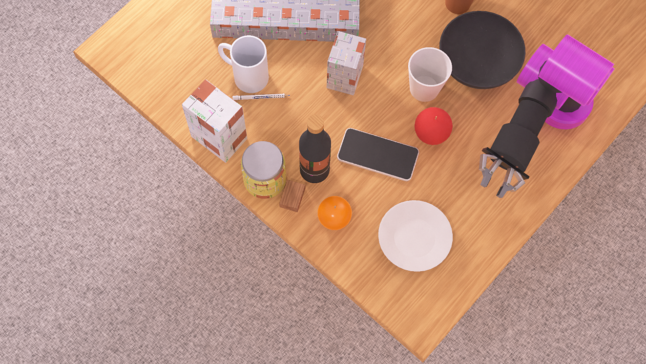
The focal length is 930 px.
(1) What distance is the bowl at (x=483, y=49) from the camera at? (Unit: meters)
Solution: About 1.97 m
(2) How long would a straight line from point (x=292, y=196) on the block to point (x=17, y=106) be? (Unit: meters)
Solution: About 1.13 m
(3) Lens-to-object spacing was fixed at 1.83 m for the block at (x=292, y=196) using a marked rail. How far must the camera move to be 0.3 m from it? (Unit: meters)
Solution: 1.53 m
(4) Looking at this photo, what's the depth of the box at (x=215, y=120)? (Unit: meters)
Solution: About 1.74 m
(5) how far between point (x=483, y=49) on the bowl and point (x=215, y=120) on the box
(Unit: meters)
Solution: About 0.61 m
